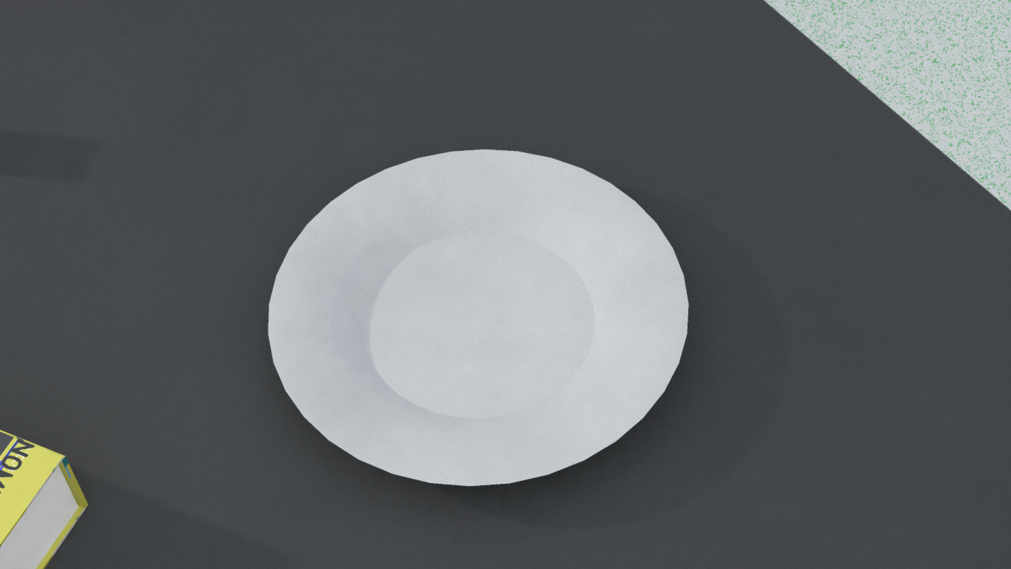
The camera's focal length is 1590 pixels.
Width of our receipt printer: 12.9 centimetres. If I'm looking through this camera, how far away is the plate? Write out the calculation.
Actual size ≈ 15.0 cm
Opposite edges: (269, 307), (687, 328)
Apparent size = √((687 − 269)² + (328 − 307)²) = 419 px
Distance from the camera = focal length × actual size ÷ apparent size = 1590 × 15.0 ÷ 419 = 56.9 cm
